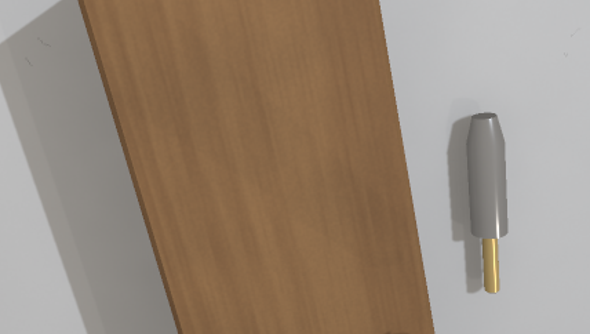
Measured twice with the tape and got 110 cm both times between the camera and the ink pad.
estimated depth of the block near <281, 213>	14 cm.
